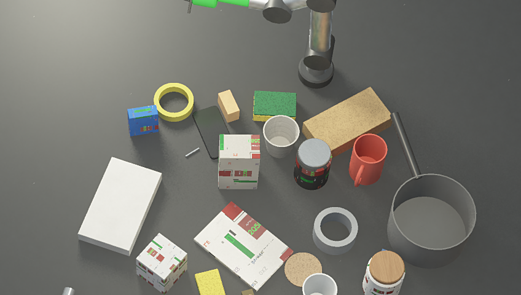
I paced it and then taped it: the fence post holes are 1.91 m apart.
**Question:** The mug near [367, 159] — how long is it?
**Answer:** Estimated 0.13 m.

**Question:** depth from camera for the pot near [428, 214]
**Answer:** The pot near [428, 214] sits about 3.6 m away.

